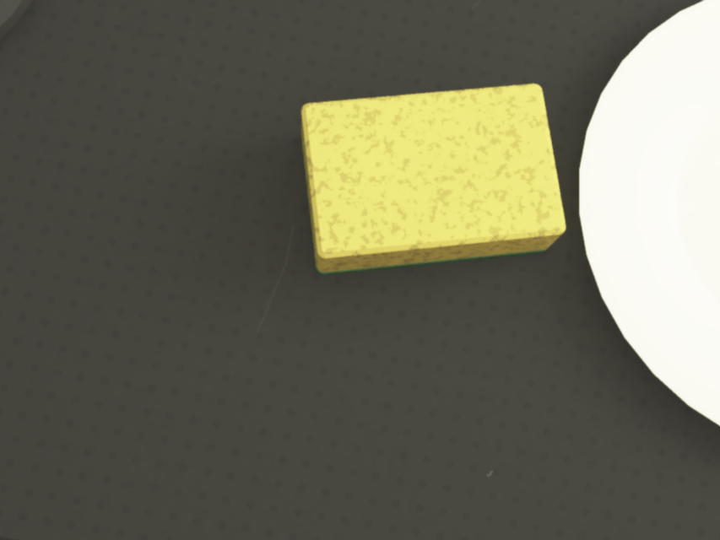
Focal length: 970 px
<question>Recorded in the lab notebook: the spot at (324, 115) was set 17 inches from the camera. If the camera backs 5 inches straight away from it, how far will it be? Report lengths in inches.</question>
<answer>22 inches</answer>
